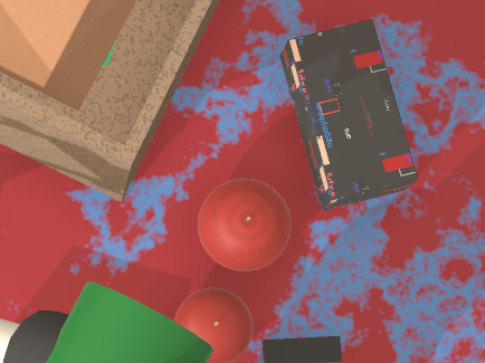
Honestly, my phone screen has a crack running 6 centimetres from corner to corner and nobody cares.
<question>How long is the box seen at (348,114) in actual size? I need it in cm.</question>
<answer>14 centimetres</answer>
